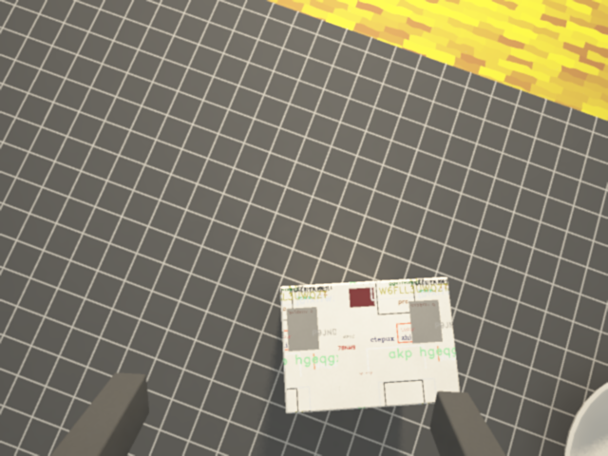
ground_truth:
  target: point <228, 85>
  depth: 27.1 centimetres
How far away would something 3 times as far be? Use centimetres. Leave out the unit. 81.3
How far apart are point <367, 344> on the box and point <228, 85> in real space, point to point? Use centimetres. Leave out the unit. 19.8
